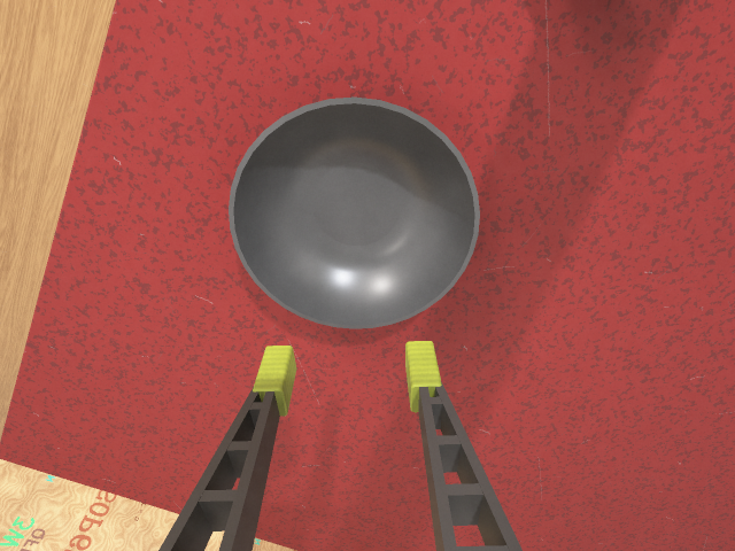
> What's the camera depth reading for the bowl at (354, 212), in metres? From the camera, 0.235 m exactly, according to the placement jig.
The depth is 0.235 m.
